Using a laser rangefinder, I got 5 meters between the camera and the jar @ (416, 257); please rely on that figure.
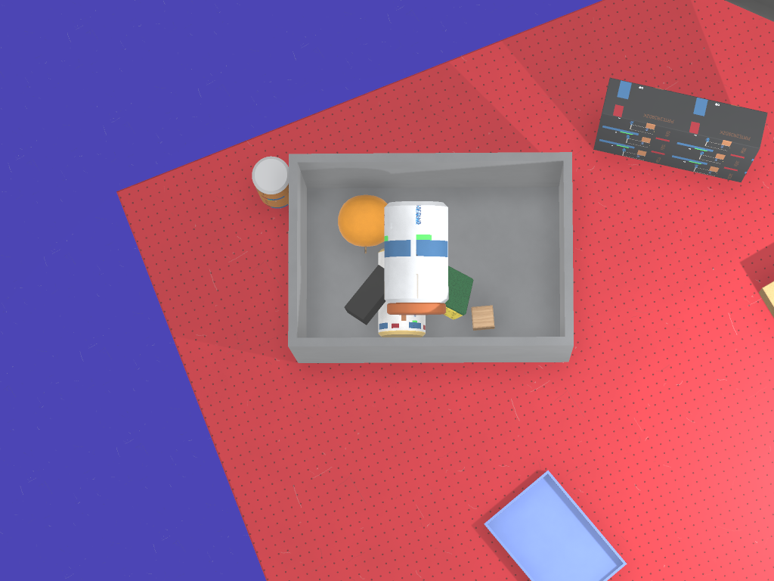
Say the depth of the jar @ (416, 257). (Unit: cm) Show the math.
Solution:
Depth ≈ 500.0 cm (as stated)
So the depth is 500.0 cm.
